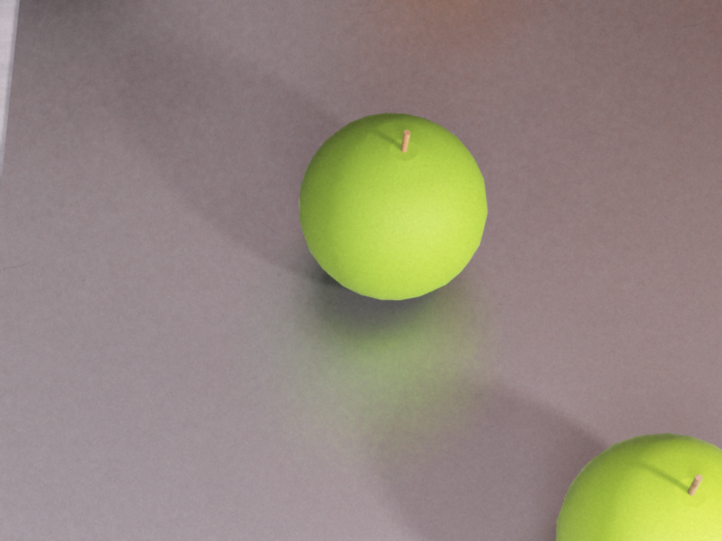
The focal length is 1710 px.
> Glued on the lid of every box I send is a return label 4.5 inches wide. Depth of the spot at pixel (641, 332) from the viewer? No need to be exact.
~28 inches.
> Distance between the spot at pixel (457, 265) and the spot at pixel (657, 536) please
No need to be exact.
~6 inches.
